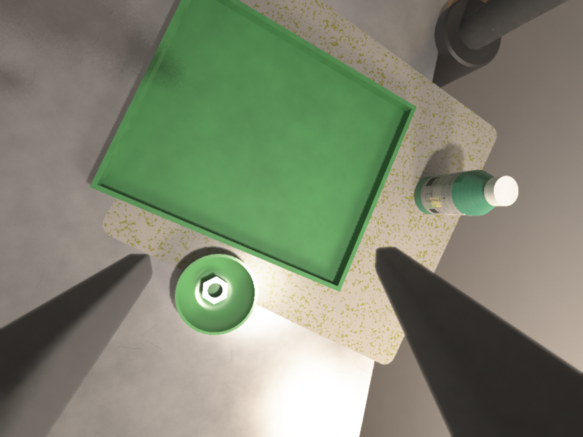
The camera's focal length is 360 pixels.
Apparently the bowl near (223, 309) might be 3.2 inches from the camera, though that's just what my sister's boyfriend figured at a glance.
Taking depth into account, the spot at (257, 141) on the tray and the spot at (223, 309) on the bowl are 7.7 inches apart.
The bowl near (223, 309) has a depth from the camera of 16.2 inches.
